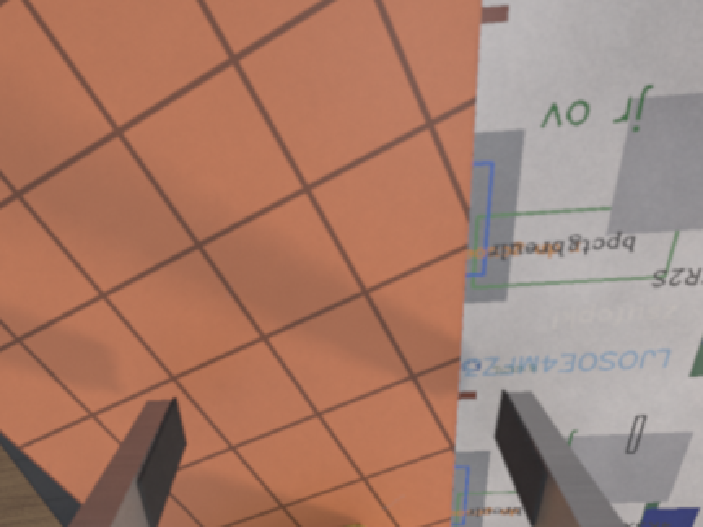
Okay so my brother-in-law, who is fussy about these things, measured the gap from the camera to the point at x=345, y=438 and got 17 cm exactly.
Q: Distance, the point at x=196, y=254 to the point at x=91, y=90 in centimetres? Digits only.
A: 4.8
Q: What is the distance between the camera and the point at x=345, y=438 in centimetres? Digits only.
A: 17
